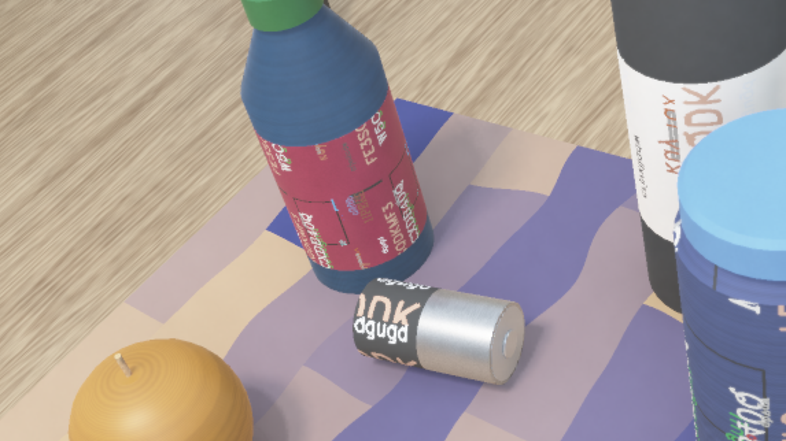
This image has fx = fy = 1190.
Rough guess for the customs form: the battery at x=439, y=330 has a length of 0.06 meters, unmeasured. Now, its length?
0.07 meters
